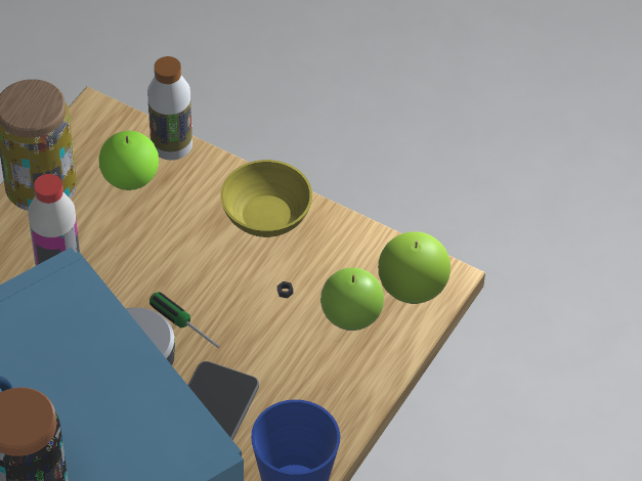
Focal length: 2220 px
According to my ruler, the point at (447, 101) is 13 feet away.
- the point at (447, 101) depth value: 13 feet
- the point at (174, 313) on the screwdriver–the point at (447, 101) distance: 4.9 feet
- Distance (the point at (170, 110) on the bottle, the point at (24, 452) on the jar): 2.5 feet
